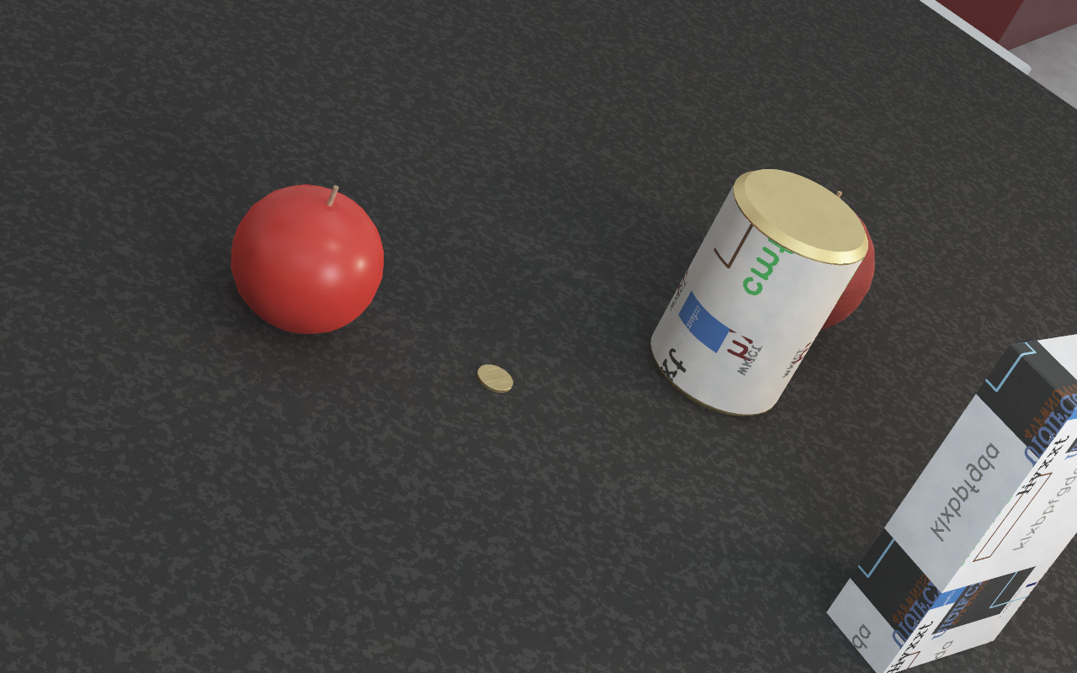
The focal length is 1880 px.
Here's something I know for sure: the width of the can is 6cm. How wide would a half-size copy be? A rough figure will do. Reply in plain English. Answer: That would be 3cm.
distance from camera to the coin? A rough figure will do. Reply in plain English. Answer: The camera sees the coin at a depth of 76cm.
